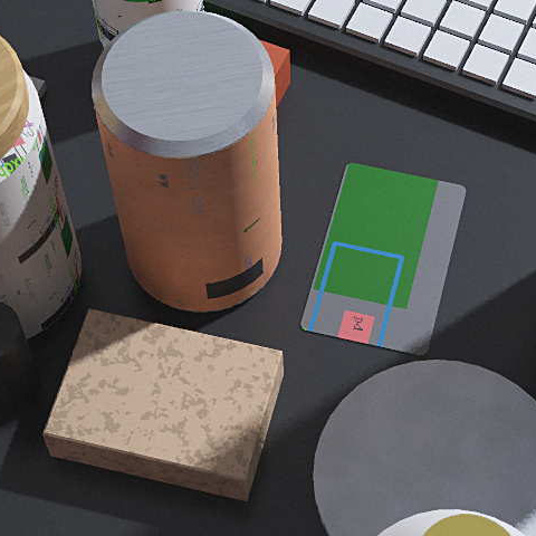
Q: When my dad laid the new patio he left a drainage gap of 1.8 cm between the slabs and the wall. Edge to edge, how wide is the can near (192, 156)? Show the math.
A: Depth ≈ 57.4 cm
Endpoints: (110, 179), (278, 142)
Size in the image = √((278 - 110)² + (179 - 142)²) = 172 px
Focal length ≈ 1530 px
Real size = depth · size in the image / focal length = 57.4 · 172 / 1530 = 6.5 cm
